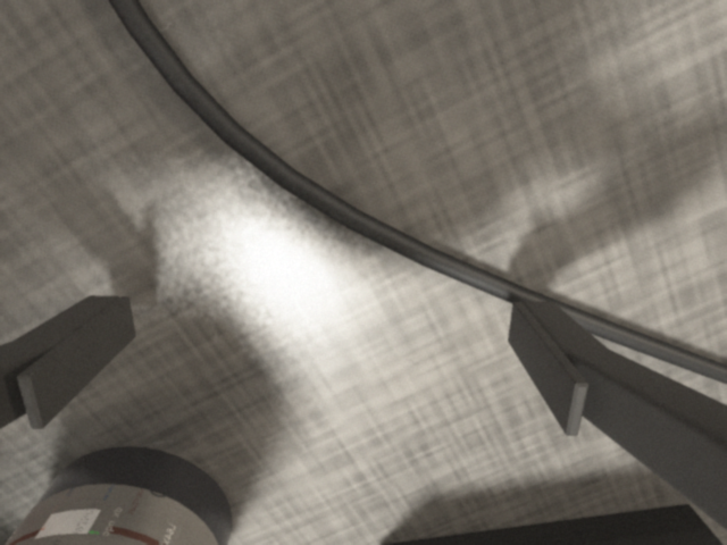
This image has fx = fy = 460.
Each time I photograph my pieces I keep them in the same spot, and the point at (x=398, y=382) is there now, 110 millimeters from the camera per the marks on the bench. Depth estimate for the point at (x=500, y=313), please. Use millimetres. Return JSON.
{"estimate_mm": 105}
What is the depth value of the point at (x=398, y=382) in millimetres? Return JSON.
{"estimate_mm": 110}
